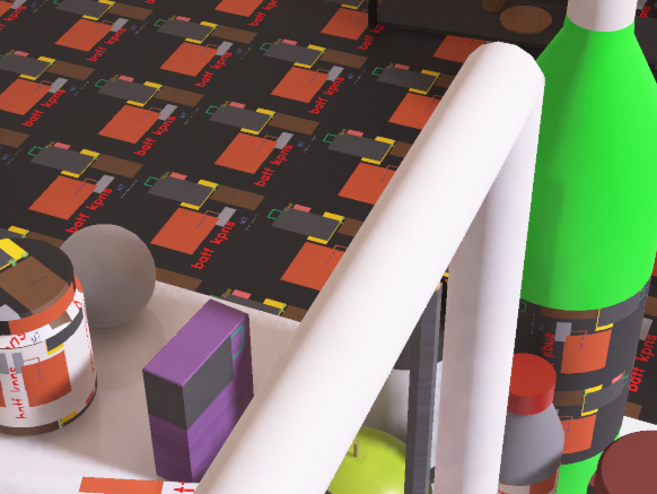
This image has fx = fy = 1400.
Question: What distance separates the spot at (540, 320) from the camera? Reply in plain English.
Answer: Looks like 0.702 m.

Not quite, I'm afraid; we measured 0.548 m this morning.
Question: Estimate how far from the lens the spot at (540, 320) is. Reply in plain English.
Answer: 0.548 m, going by the figure you gave.

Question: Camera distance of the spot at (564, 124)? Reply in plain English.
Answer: 0.5 m.

